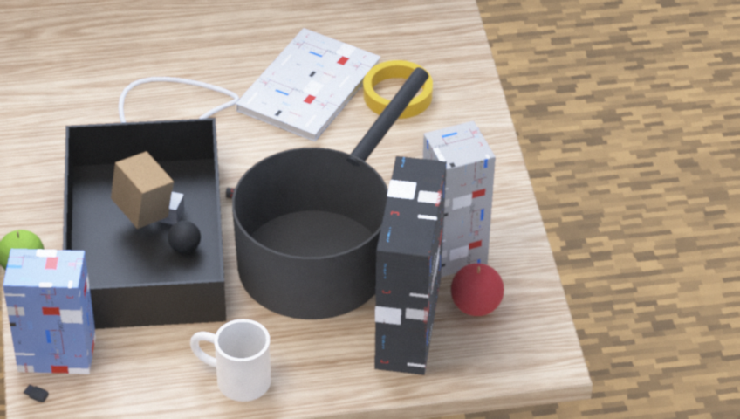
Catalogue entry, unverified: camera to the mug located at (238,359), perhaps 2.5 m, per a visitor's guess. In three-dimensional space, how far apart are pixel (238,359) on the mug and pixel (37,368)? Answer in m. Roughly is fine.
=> 0.3 m
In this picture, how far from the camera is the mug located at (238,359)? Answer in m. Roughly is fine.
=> 2.4 m
